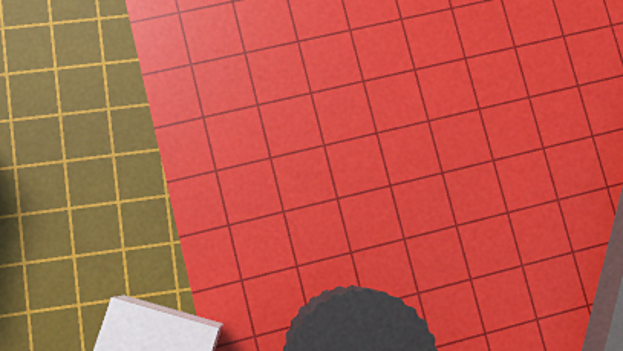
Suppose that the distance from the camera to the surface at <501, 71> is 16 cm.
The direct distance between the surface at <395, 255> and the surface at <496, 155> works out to 3 cm.
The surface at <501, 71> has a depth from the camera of 16 cm.
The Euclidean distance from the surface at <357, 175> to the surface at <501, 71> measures 4 cm.
